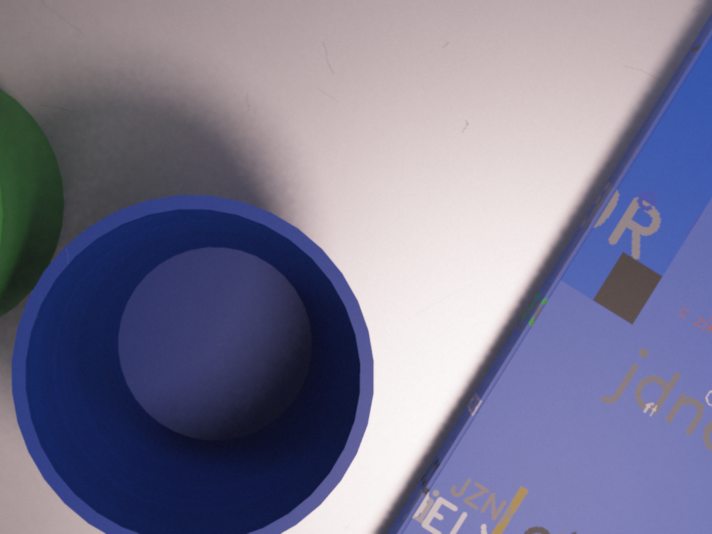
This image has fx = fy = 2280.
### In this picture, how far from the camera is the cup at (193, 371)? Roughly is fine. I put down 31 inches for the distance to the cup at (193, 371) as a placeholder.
Estimated at 23 inches.

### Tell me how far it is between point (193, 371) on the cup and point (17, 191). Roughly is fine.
Estimated: 4 inches.

